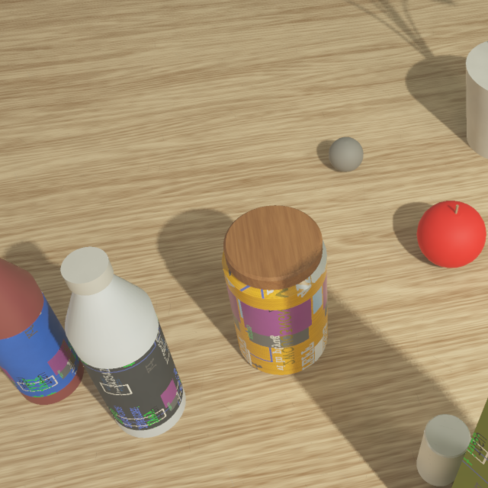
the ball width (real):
3.8 cm
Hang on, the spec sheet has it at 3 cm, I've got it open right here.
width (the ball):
3 cm
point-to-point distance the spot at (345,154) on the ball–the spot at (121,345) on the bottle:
28.6 cm
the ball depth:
57 cm
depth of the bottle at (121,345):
35.1 cm
